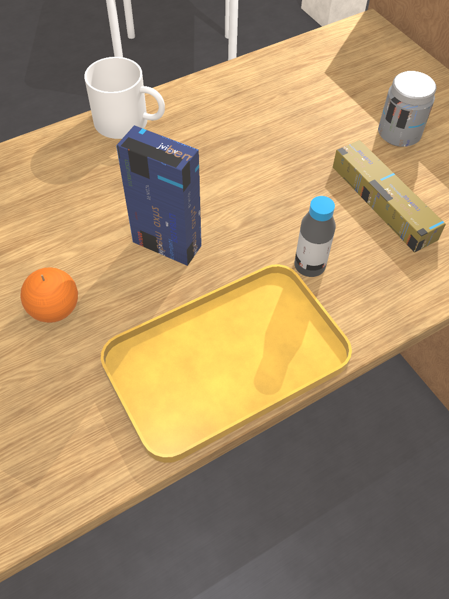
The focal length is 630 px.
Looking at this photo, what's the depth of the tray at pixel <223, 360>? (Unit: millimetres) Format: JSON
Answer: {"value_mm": 782}
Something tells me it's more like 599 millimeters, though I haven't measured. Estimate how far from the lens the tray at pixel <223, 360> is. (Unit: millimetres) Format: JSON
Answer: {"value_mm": 782}
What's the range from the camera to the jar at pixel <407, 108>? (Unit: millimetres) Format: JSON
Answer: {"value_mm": 937}
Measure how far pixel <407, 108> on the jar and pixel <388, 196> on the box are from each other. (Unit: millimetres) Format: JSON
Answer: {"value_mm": 150}
